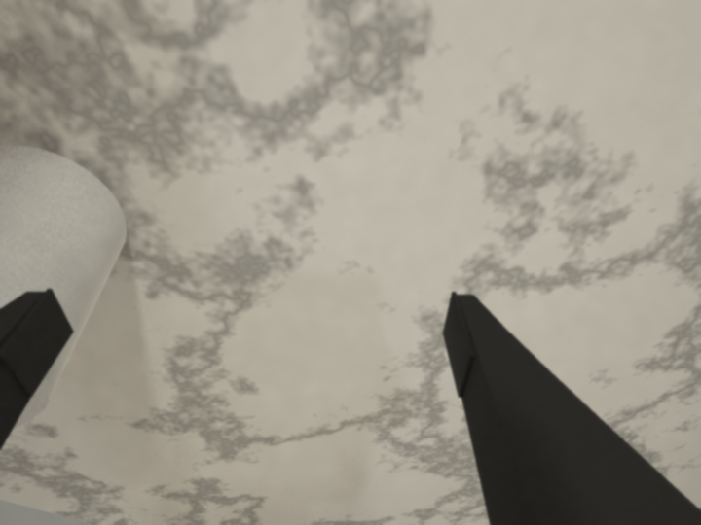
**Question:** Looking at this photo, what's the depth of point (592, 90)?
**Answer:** 13.3 cm.

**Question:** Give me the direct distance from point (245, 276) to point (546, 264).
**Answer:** 11.8 cm.

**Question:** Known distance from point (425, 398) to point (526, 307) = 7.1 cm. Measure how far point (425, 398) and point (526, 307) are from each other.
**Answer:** 7.1 cm.

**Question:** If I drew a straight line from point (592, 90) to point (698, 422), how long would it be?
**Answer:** 24.5 cm.

